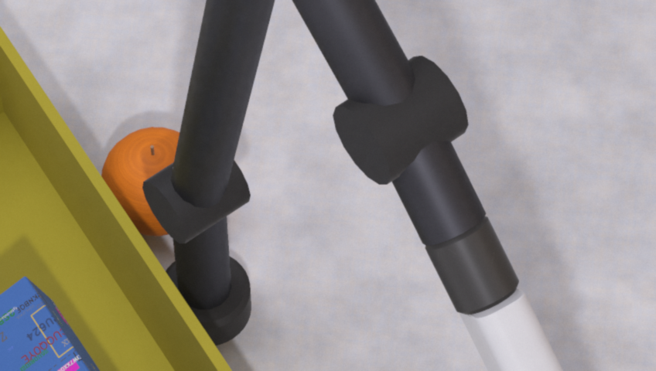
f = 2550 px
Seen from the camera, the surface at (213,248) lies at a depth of 183 centimetres.
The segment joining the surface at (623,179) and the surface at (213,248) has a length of 36 centimetres.
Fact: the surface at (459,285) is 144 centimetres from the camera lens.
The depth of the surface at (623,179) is 200 centimetres.
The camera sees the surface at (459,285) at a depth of 144 centimetres.
